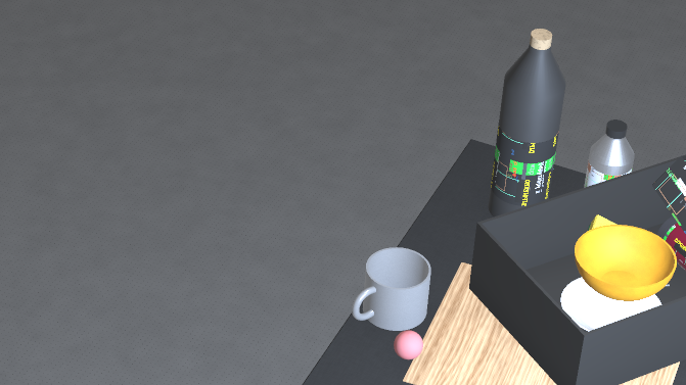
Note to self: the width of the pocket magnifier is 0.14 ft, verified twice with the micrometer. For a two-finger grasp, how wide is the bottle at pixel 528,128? 0.3 ft.
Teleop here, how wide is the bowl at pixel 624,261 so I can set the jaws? 0.4 ft.
